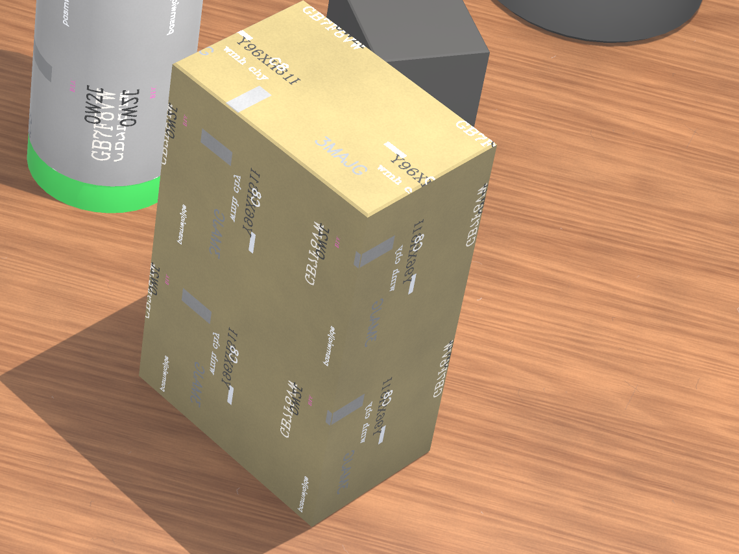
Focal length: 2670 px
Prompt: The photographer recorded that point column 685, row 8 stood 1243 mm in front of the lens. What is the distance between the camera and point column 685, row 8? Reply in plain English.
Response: The depth is 1243 mm.

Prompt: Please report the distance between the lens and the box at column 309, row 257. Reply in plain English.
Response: It's 925 mm away.

